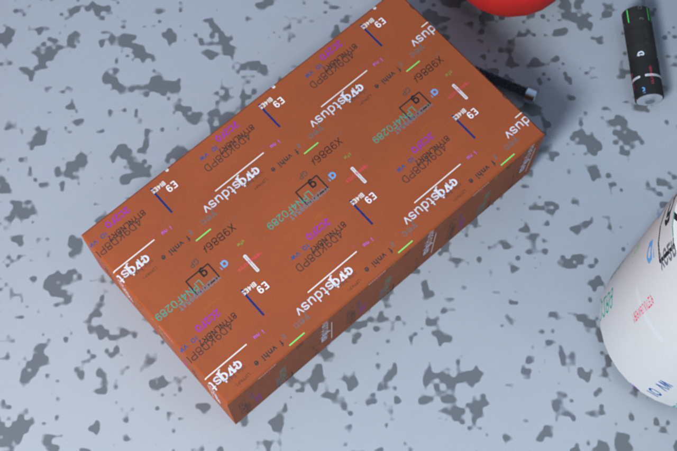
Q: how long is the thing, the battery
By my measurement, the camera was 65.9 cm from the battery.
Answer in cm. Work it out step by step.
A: Depth = 65.9 cm (from the question)
Edges: (635, 6), (650, 104)
Size in pixels = sqrt((650 - 635)^2 + (104 - 6)^2) = 99 px
Focal length ≈ 1140 px
True size = depth * size in pixels / focal length = 65.9 * 99 / 1140 = 5.7 cm
